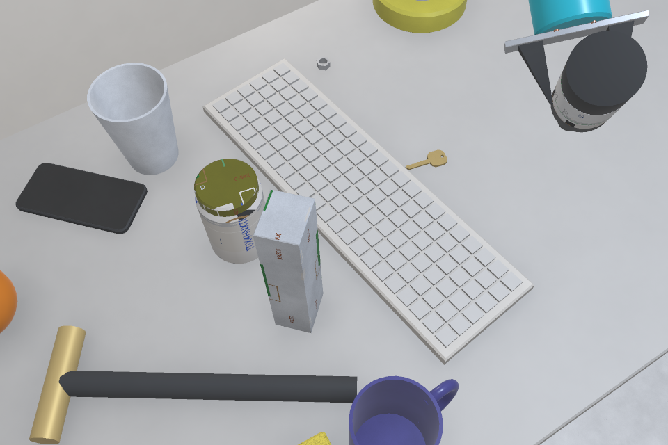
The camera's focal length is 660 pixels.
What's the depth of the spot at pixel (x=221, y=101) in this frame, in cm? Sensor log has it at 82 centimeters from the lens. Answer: 82 centimeters.
